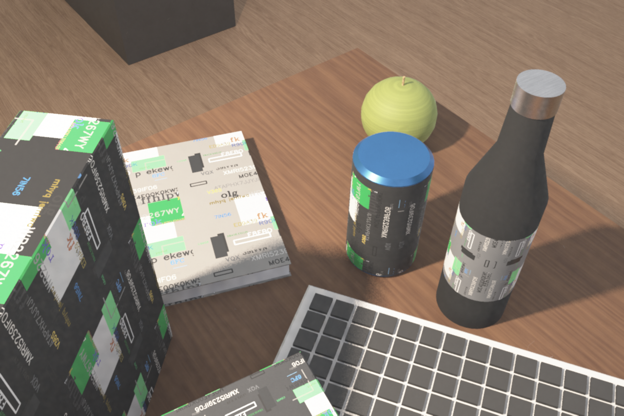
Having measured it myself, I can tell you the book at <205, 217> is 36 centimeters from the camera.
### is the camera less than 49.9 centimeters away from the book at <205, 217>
yes

